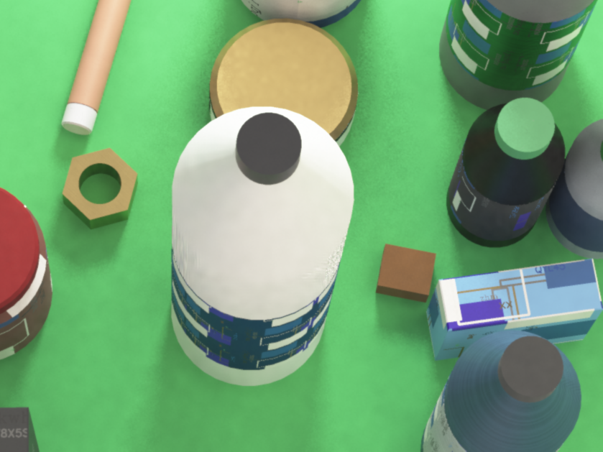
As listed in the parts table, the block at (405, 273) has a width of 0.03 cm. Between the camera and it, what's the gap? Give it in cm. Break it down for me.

0.03 cm can't be right, so I'll go by the picture.
Physical size ≈ 2.9 cm
Edges: (380, 268), (431, 278)
Size in pixels = √((431 - 380)² + (278 - 268)²) = 52 px
Focal length ≈ 2580 px
Distance = focal length × physical size / size in pixels = 2580 × 2.9 / 52 = 143.9 cm
